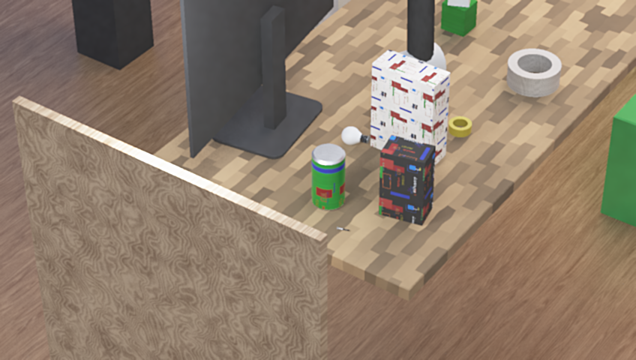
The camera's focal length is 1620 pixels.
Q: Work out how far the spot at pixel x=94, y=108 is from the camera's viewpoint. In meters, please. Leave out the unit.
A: 5.01
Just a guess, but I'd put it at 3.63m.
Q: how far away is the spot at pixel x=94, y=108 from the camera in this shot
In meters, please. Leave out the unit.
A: 5.01
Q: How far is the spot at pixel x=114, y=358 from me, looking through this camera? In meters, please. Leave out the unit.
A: 3.18
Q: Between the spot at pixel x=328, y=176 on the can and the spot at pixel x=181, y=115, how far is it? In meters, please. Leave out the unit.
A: 1.89
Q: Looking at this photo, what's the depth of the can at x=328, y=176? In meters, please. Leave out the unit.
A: 3.15
